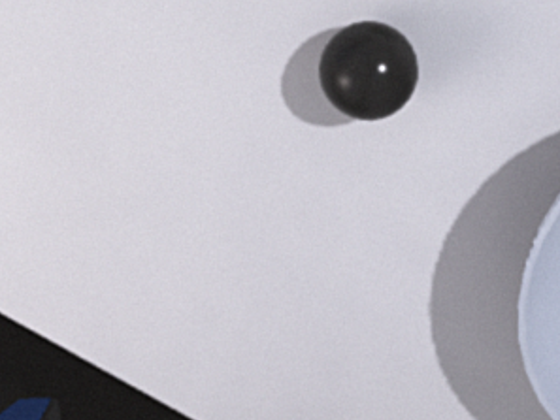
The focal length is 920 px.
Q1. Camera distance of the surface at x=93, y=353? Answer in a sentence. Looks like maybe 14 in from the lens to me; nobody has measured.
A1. The depth of the surface at x=93, y=353 is 18.4 in.

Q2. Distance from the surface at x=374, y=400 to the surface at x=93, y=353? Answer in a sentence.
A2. Taking depth into account, the surface at x=93, y=353 and the surface at x=374, y=400 are 5.5 in apart.

